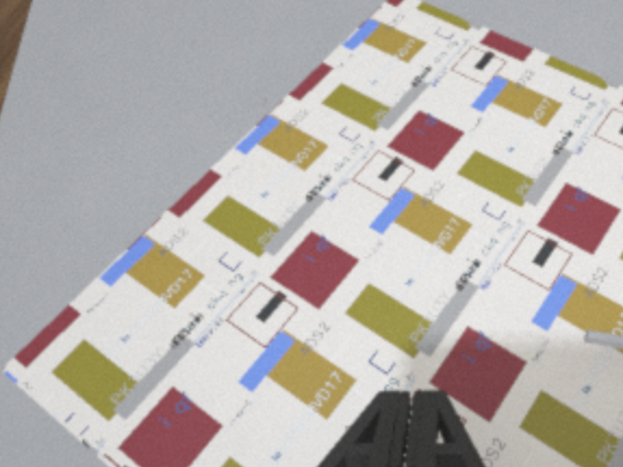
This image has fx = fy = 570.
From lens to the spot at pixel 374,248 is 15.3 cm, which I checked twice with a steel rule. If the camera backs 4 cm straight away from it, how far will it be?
19.3 cm

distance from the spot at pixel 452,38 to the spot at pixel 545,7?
6.5 cm

